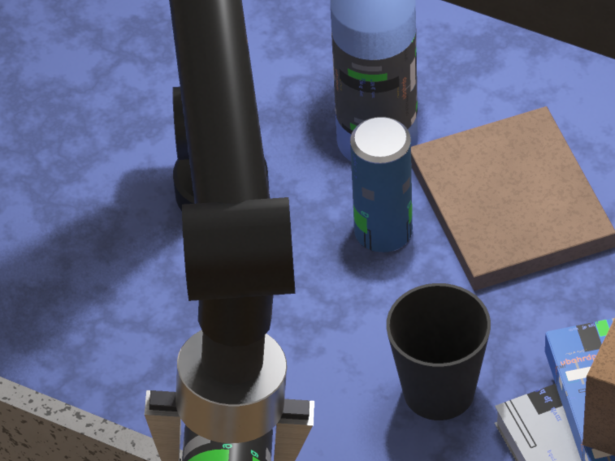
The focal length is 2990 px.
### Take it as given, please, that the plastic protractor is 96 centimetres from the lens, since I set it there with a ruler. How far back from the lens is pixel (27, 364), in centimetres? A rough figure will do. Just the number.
265

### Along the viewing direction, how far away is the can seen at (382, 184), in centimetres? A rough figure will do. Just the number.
263

